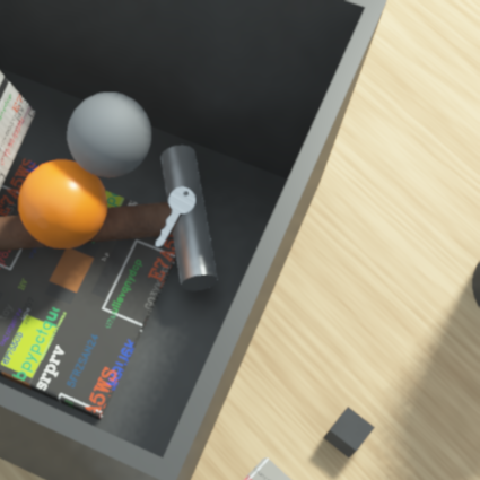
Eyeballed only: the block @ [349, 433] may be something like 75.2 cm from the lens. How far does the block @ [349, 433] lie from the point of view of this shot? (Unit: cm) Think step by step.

Real size: about 2.1 cm
Endpoints: (336, 422), (361, 442)
Apparent size = sqrt((361 - 336)^2 + (442 - 422)^2) = 32 px
Focal length: about 900 px
Distance from the camera = focal length * real size / apparent size = 900 * 2.1 / 32 = 59.1 cm
